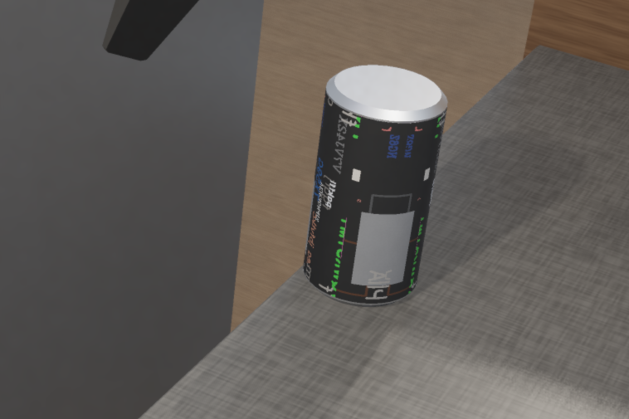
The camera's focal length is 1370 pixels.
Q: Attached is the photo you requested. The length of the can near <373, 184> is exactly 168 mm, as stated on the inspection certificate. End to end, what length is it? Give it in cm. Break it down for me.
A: Physical size = 16.8 cm (your figure)
There's nothing to calculate: the length is 16.8 cm.
